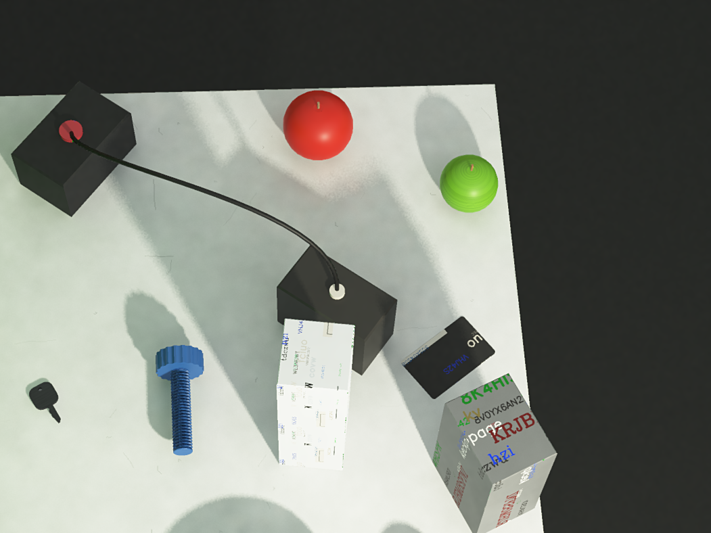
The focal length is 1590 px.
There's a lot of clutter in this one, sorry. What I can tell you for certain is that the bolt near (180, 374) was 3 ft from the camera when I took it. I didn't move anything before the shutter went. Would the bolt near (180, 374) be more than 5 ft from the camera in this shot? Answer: no
